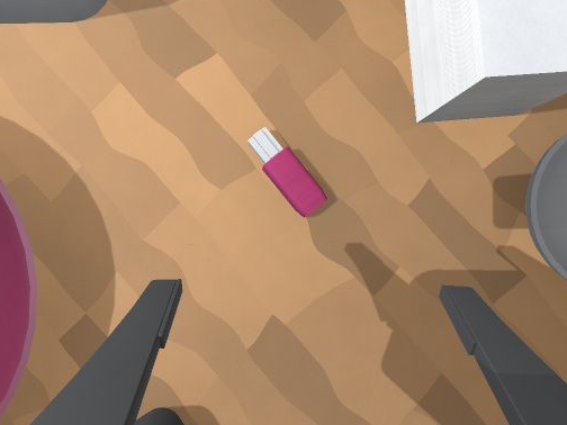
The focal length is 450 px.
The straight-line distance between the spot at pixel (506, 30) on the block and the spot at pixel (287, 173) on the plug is 11 centimetres.
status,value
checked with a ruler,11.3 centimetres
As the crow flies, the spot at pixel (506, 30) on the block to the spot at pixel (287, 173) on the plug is 11.3 centimetres.
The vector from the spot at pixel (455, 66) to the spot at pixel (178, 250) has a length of 16.3 centimetres.
